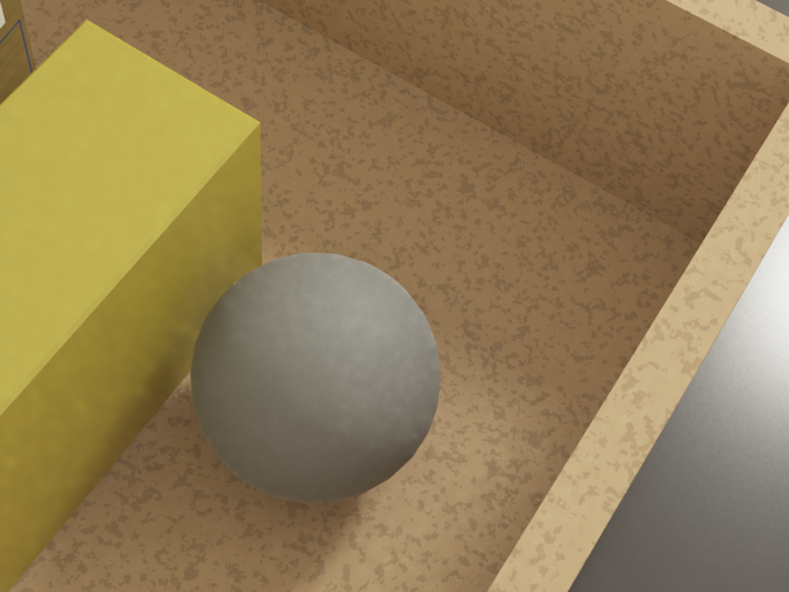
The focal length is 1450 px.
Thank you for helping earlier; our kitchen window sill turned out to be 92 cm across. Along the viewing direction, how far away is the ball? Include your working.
True size ≈ 5.1 cm
Edges: (206, 439), (424, 316)
Size in the image = √((424 - 206)² + (439 - 316)²) = 250 px
Distance from the camera = focal length × true size / size in the image = 1450 × 5.1 / 250 = 29.6 cm
